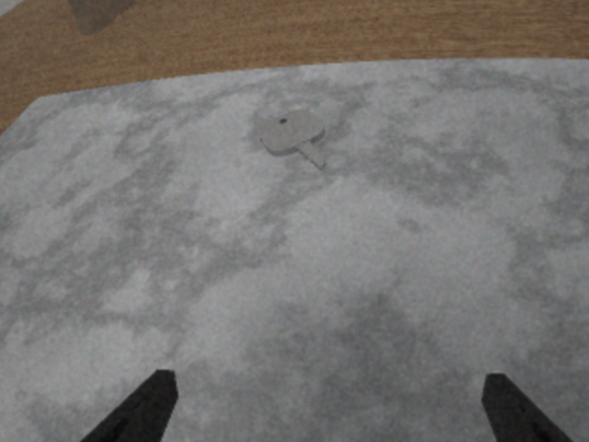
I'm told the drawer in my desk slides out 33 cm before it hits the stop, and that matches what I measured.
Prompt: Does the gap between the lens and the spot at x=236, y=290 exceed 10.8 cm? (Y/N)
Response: Y

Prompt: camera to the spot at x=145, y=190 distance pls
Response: 22.2 cm

